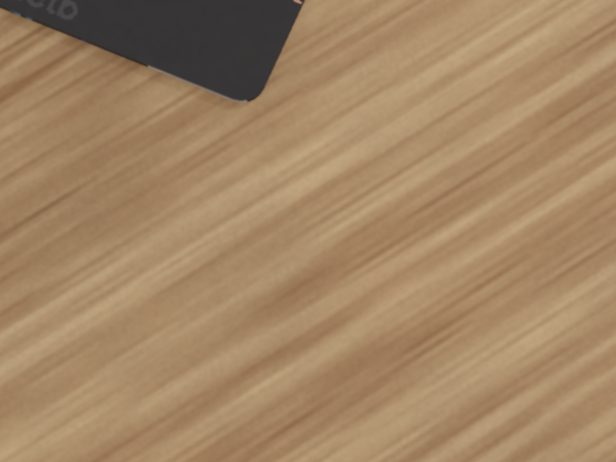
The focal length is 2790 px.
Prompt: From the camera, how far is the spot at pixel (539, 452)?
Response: Close to 36.6 cm.

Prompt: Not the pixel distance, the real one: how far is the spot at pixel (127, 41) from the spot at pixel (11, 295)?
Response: It's about 3.9 cm.

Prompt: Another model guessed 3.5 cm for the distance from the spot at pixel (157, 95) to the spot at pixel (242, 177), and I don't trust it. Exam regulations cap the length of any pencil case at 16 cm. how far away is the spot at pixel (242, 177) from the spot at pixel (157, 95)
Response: I get 1.7 cm.

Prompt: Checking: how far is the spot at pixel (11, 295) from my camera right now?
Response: Close to 37.3 cm.

